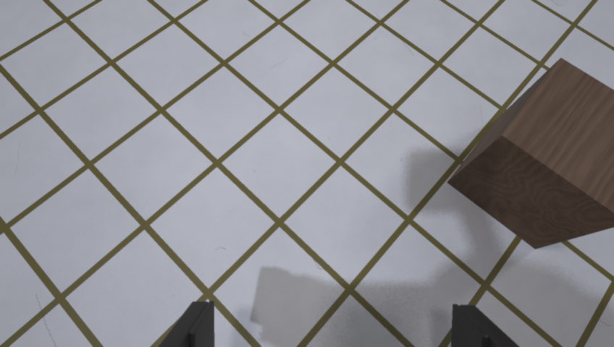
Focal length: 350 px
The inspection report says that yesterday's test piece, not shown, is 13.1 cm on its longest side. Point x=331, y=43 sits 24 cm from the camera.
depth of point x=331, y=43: 24 cm.
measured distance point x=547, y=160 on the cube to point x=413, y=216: 7 cm.
